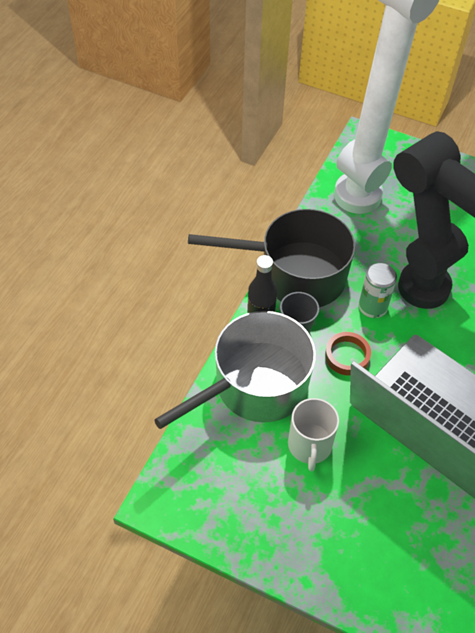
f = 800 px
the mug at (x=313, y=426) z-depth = 1.62 m
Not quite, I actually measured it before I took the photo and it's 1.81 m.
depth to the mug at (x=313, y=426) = 1.81 m
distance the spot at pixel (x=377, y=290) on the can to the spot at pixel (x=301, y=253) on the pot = 0.28 m
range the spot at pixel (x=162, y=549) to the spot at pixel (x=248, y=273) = 1.09 m
